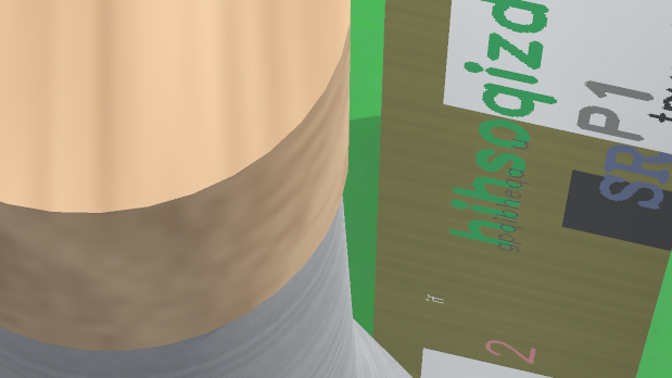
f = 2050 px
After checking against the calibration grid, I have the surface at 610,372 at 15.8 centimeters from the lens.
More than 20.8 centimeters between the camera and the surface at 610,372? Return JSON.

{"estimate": false}

